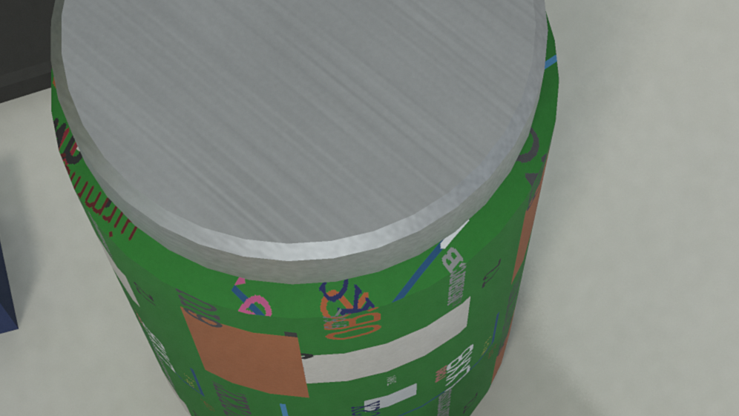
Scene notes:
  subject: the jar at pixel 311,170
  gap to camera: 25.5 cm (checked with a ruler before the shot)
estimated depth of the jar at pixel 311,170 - 25.5 cm
